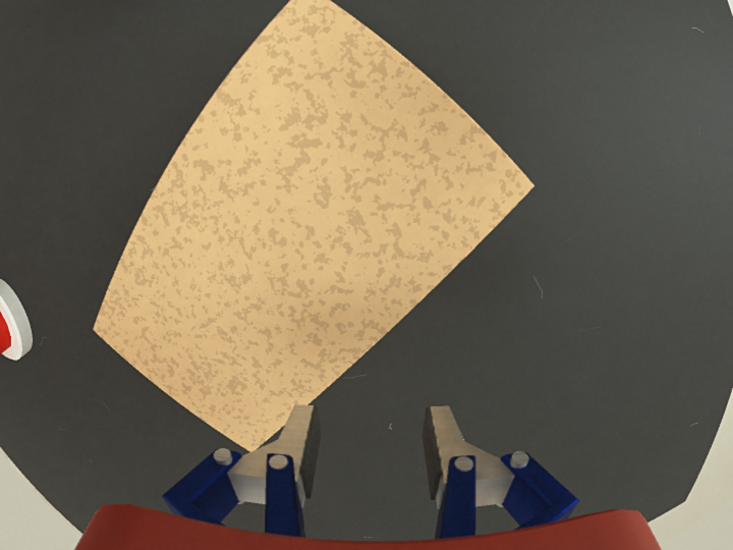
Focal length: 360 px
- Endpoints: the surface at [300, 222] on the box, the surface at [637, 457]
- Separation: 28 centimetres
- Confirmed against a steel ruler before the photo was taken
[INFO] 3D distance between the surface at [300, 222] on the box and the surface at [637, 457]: 28 centimetres
